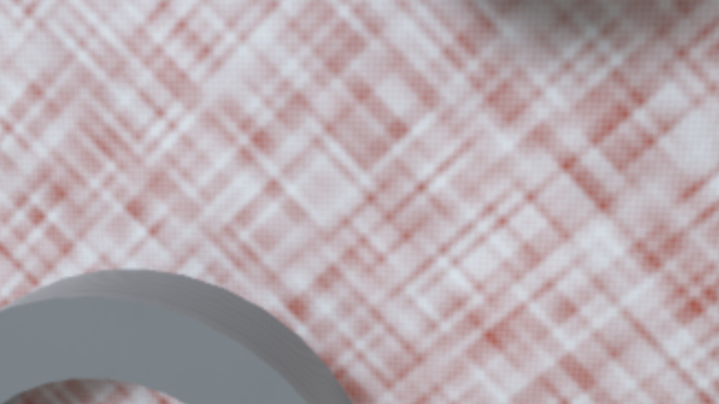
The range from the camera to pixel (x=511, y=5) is 17 cm.
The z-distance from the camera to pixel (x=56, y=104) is 18 cm.
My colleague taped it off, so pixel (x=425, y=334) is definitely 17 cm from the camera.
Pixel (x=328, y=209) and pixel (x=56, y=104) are 6 cm apart.
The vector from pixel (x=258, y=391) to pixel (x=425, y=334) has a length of 4 cm.
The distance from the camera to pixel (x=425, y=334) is 17 cm.
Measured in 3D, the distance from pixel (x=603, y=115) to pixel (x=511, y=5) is 3 cm.
